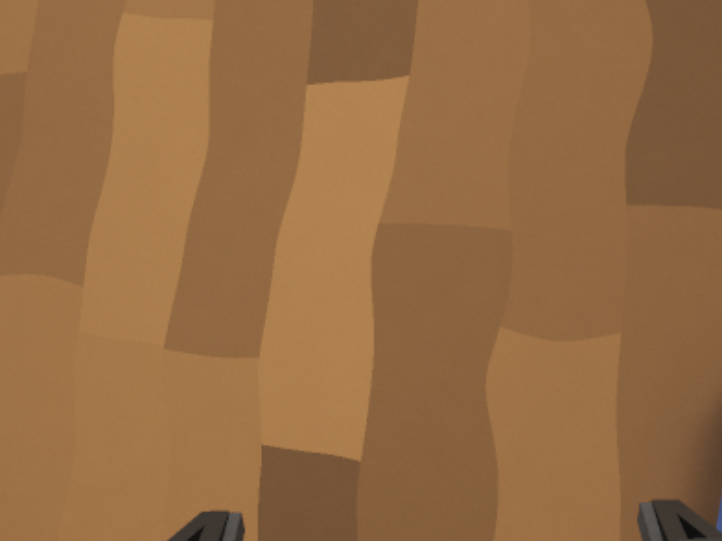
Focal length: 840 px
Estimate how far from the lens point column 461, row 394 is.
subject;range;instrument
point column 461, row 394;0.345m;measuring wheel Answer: 0.345m
